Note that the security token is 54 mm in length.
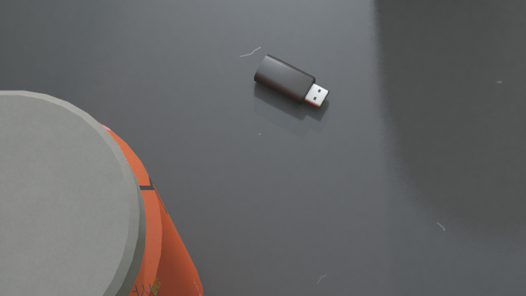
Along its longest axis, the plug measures 28 mm.
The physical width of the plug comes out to 12 mm.
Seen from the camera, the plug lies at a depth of 388 mm.
